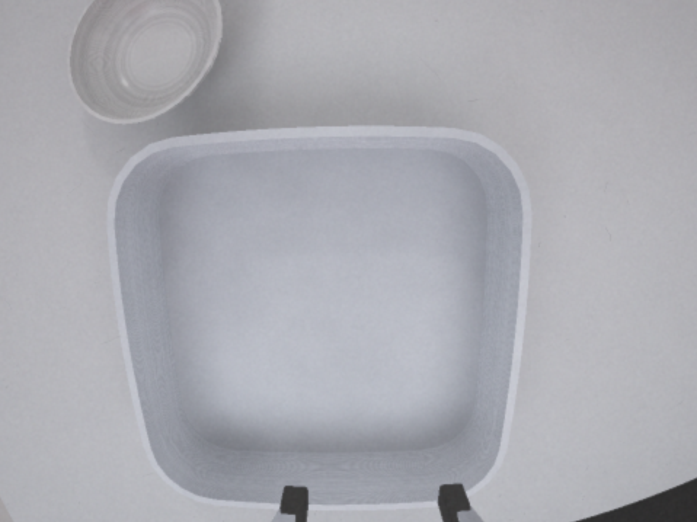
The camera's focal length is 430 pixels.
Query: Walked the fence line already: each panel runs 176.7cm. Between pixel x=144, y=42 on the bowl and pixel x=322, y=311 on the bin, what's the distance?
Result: 28.5cm
